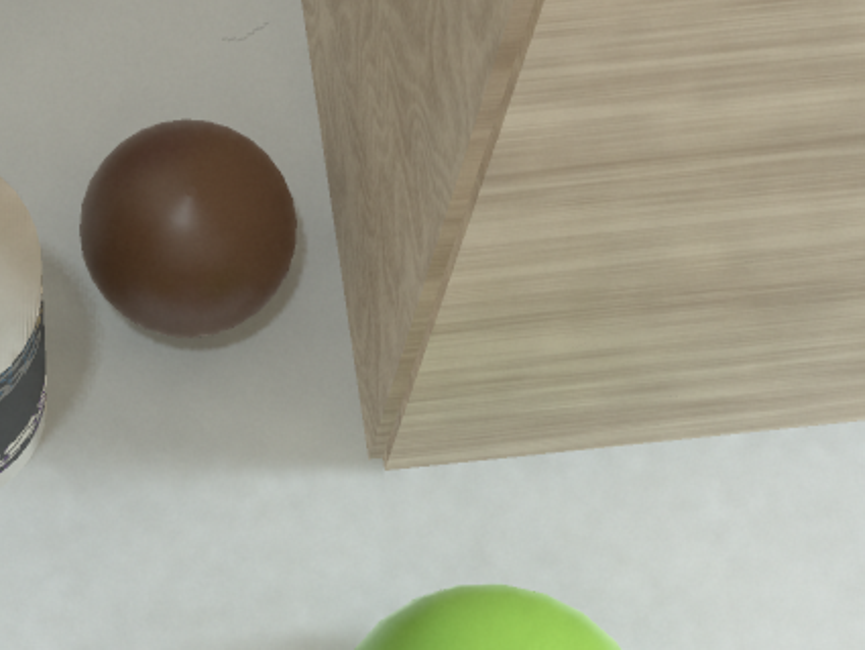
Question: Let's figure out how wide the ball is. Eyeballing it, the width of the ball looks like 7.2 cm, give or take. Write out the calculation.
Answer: Distance from the camera ~ 81.1 cm
Edge pixels: (112, 152), (265, 305)
Size in pixels = sqrt((265 - 112)**2 + (305 - 152)**2) = 216 px
Focal length ~ 3160 px
Real size = distance from the camera * size in pixels / focal length = 81.1 * 216 / 3160 = 5.5 cm
